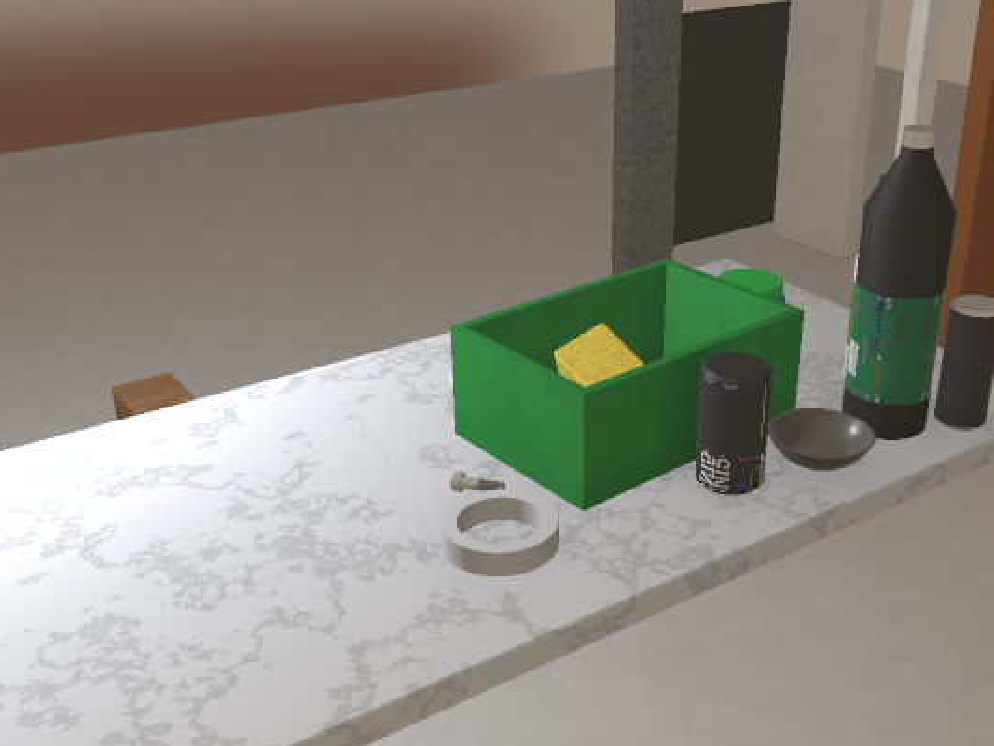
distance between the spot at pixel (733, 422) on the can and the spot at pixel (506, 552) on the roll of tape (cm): 24.6
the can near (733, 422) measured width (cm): 6.3
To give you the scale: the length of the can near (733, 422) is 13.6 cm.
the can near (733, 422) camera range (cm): 115.3
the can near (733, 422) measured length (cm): 13.6
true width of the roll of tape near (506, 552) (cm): 10.2
